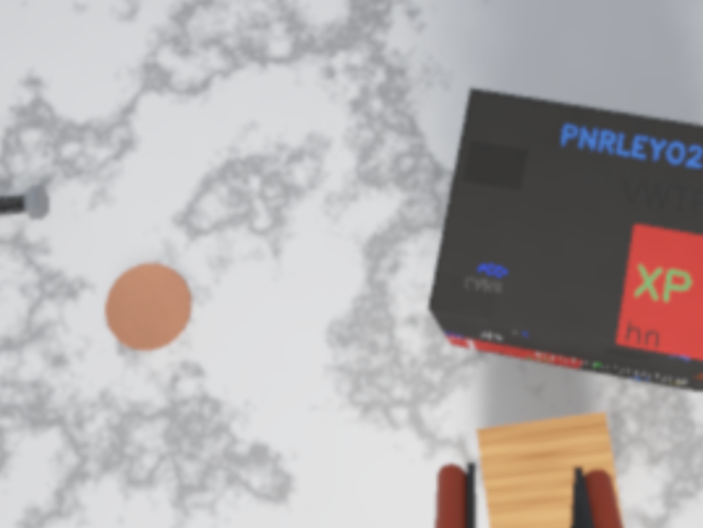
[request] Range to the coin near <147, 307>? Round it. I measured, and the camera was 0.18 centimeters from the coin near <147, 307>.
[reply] I think there's been a mix-up: it looks like 34 centimeters, not 0.18 centimeters.
